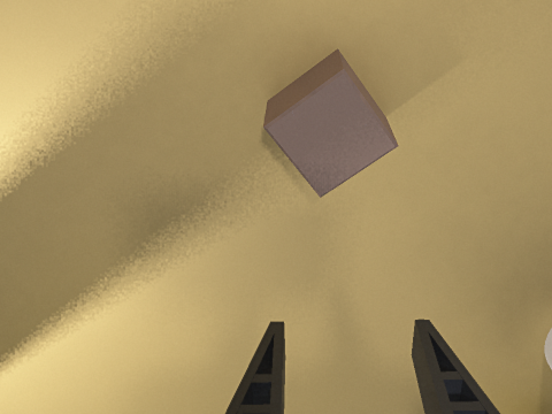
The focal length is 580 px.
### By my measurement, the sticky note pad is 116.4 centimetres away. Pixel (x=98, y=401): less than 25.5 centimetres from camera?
no

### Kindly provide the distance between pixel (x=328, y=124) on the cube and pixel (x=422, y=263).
about 10.2 centimetres

